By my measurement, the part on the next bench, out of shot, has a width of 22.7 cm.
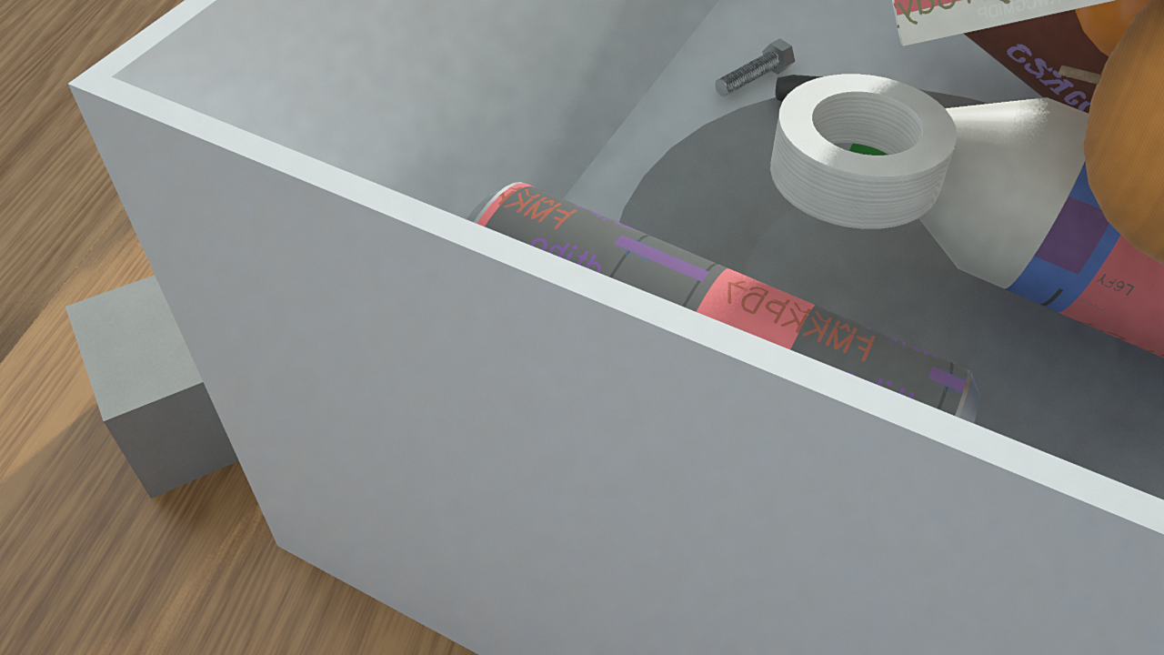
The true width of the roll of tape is 4.9 cm.
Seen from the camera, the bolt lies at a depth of 44.1 cm.
